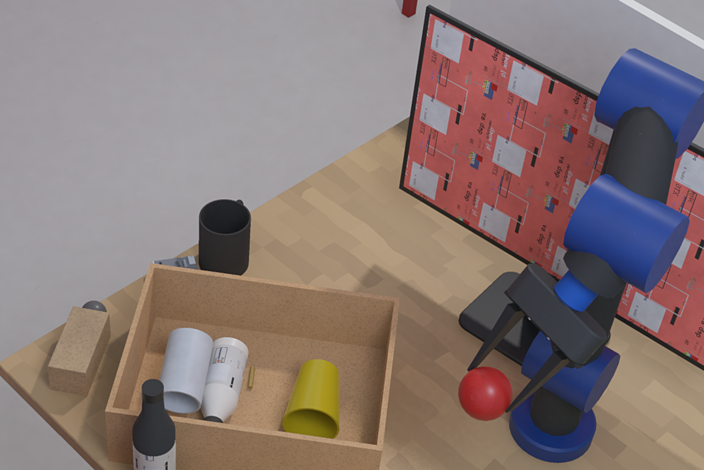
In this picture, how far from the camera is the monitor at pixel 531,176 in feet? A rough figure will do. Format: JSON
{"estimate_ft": 7}
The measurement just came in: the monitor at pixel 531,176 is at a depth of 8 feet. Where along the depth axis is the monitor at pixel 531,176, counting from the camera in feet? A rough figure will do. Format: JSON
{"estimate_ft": 8}
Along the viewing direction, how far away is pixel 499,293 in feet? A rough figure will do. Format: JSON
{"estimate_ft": 9}
